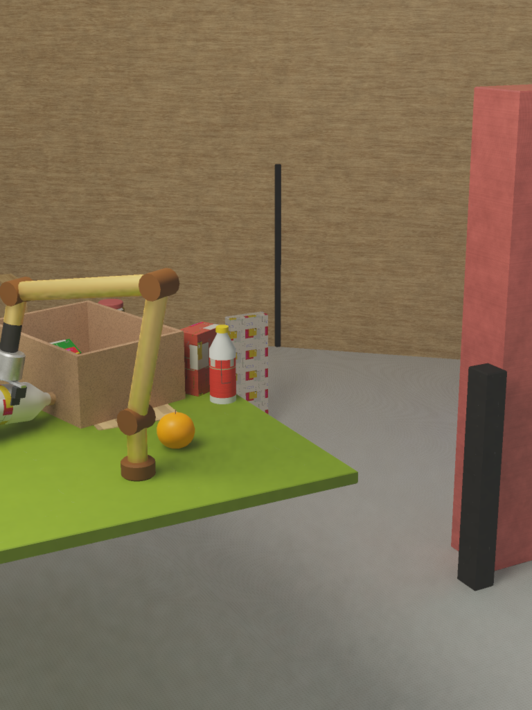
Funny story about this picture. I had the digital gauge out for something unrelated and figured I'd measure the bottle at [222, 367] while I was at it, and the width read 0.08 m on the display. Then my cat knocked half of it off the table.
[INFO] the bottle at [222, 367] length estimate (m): 0.24
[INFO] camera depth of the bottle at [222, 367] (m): 3.47
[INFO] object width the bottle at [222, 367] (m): 0.08
